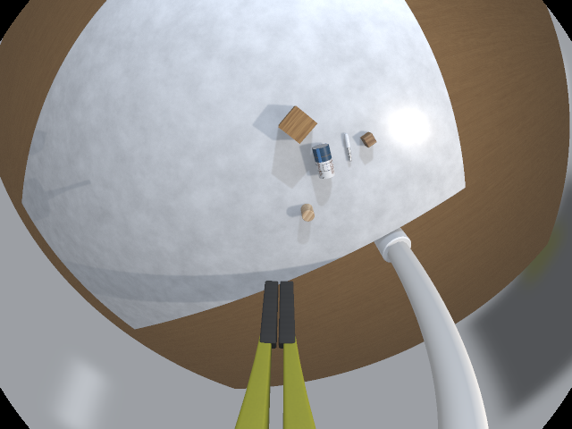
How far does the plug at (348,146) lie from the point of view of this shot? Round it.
38 cm
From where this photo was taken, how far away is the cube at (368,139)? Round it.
36 cm
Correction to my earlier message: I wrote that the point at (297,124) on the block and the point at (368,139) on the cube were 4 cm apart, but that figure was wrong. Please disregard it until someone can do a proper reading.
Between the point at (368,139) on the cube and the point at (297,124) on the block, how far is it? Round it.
14 cm
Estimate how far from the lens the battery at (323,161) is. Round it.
37 cm
